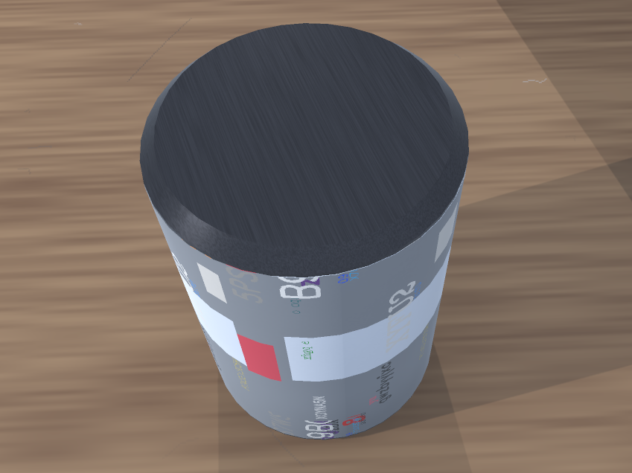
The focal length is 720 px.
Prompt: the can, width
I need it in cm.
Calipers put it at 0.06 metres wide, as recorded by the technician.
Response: 6cm

